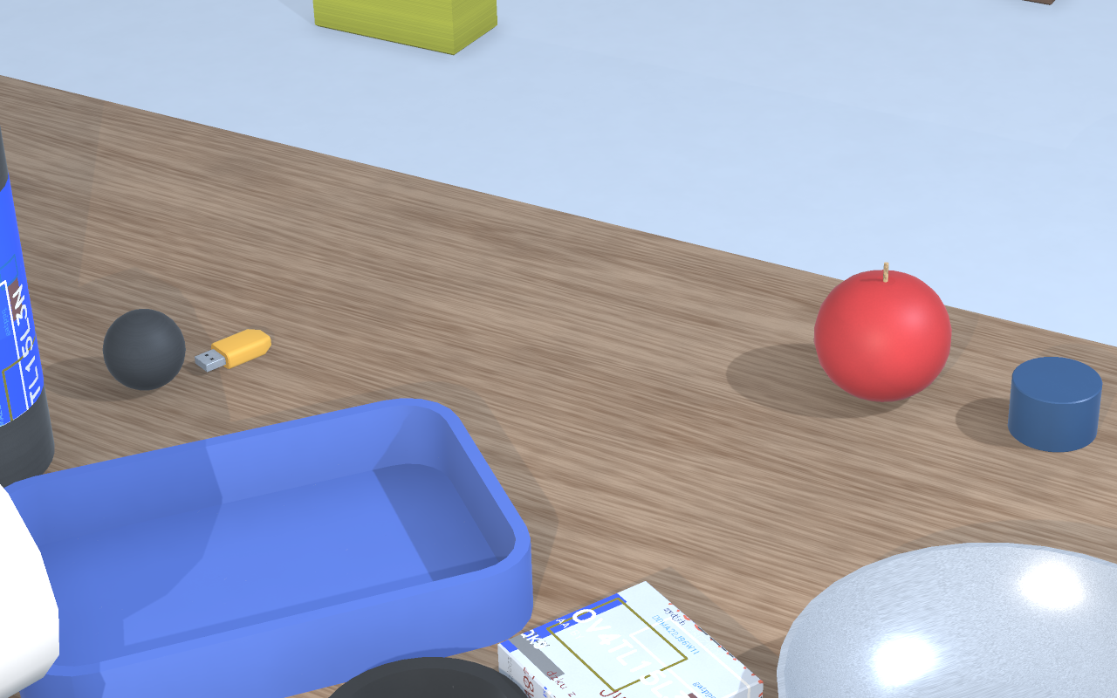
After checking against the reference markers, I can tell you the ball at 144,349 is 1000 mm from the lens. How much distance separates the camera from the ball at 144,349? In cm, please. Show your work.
Depth ≈ 100.0 cm (from the question)
Answer: 100.0 cm
